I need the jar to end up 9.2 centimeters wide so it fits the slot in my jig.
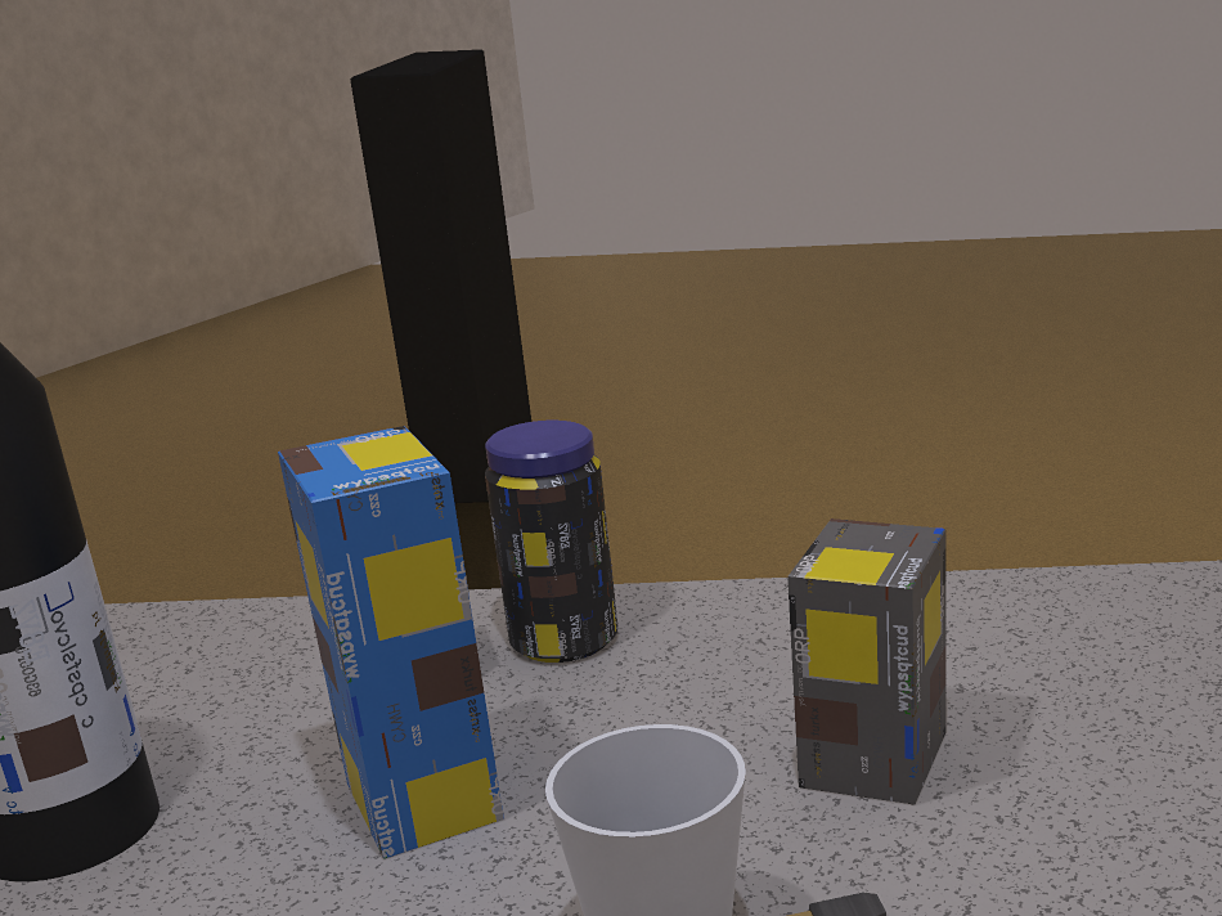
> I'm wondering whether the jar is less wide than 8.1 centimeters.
yes
